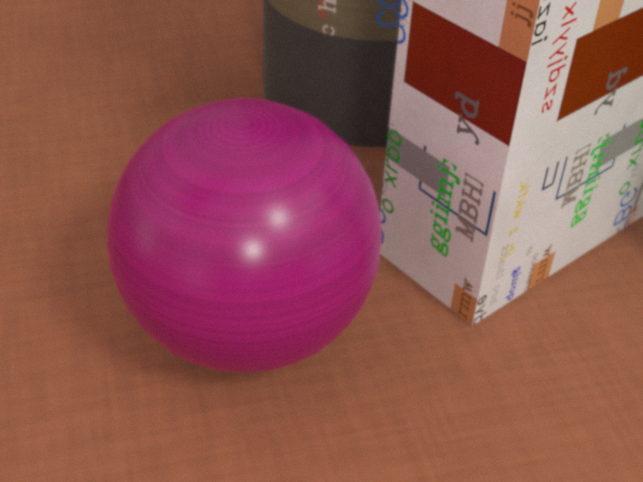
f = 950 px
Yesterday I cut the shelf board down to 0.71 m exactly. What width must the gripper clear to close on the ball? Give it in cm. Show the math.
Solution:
Distance ~ 22.0 cm
Endpoints: (147, 139), (341, 332)
Span in the image = sqrt((341 - 147)**2 + (332 - 139)**2) = 274 px
True span = distance * span in the image / focal length = 22.0 * 274 / 950 = 6.3 cm
